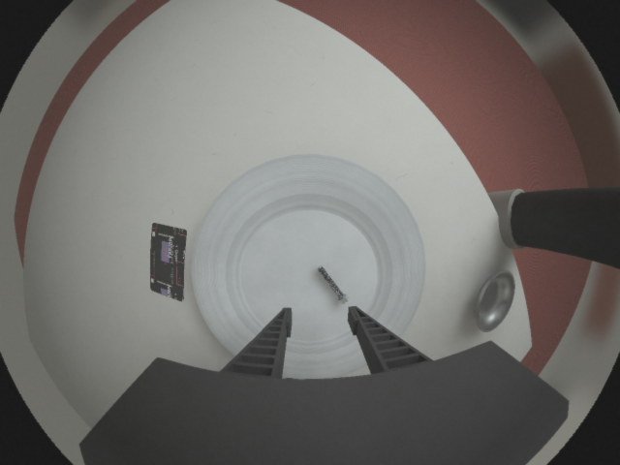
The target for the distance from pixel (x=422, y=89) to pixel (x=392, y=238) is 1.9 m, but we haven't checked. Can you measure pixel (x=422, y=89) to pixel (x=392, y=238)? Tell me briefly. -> Estimated: 1.416 m.
